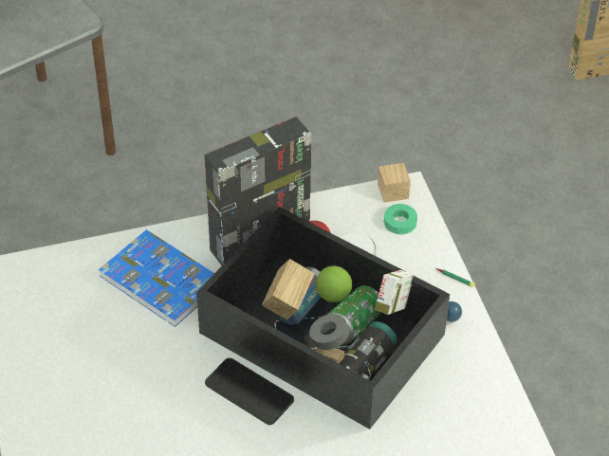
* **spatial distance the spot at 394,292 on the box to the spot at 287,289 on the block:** 0.19 m
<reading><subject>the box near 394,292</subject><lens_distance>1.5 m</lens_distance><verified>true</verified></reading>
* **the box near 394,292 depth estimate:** 1.5 m
